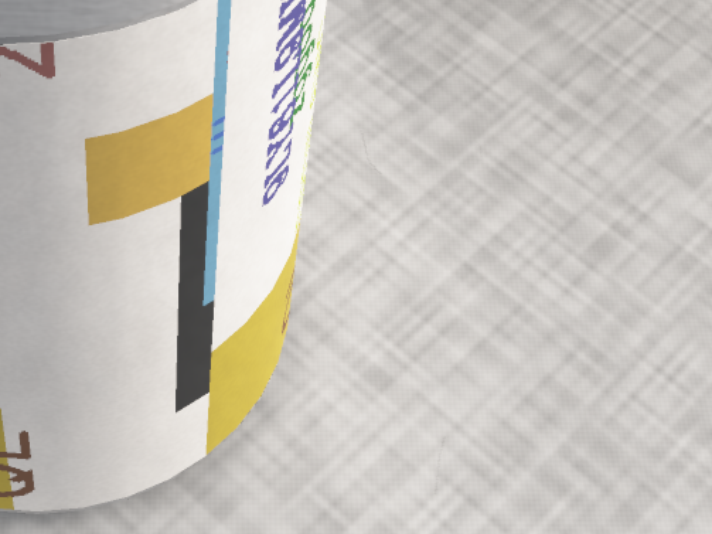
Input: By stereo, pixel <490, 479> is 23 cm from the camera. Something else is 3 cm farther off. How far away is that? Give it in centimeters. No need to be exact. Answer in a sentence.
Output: That comes to 26 cm.
